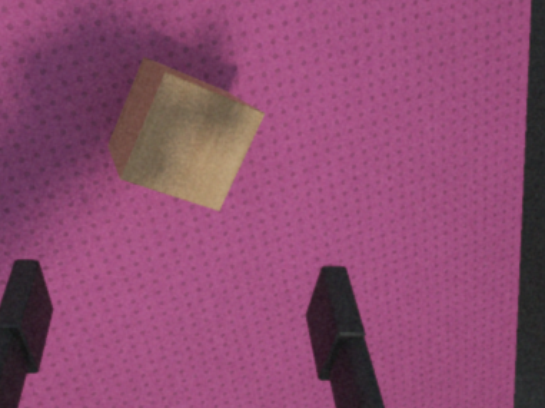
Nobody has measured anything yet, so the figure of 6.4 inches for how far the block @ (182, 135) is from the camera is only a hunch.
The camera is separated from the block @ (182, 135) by 8.9 inches.
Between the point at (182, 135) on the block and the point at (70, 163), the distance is 3.2 inches.
